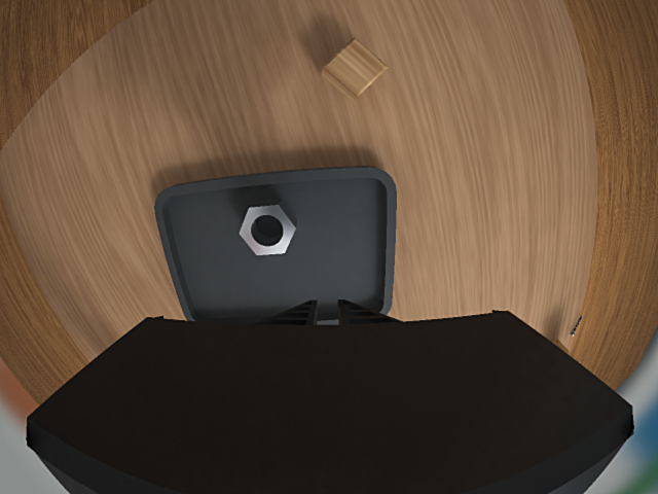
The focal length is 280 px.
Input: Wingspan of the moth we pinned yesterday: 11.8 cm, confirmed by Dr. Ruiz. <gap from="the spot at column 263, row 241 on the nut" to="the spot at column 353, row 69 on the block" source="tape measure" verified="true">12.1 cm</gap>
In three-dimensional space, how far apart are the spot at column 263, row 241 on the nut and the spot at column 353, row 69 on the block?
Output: 12.1 cm.
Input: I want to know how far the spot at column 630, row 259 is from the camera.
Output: 133.8 cm.
